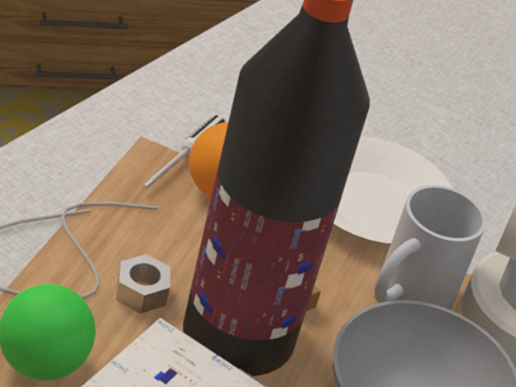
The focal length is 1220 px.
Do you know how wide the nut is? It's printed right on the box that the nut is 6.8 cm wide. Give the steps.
Physical span ≈ 6.8 cm (given)
So the width is 6.8 cm.
